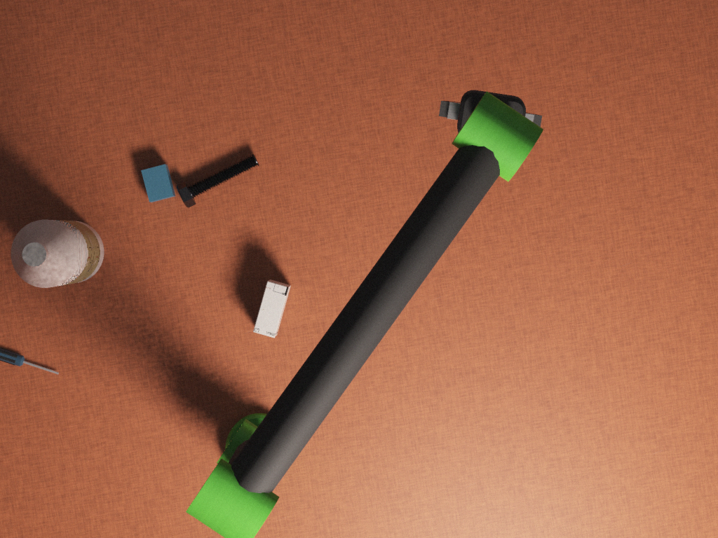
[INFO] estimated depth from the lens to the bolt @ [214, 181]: 2.6 m
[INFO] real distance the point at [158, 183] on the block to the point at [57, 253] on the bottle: 0.3 m
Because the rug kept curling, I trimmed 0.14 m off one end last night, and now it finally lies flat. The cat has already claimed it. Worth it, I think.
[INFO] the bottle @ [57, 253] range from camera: 2.3 m
